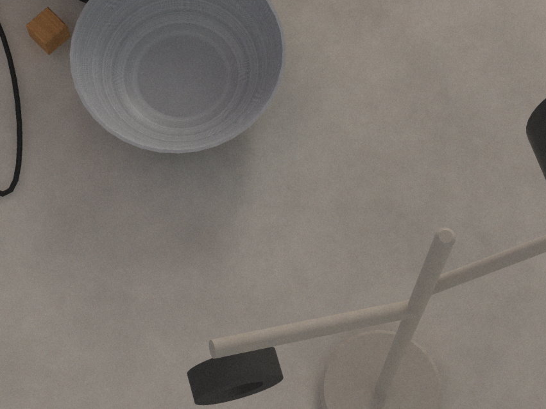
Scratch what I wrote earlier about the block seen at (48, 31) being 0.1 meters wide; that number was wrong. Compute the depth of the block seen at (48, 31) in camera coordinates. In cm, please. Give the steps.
Physical span ≈ 3.0 cm
Endpoints: (35, 41), (60, 20)
Apparent span = √((60 - 35)² + (41 - 20)²) = 33 px
Focal length ≈ 1410 px
Depth = focal length × physical span / apparent span = 1410 × 3.0 / 33 = 128.2 cm
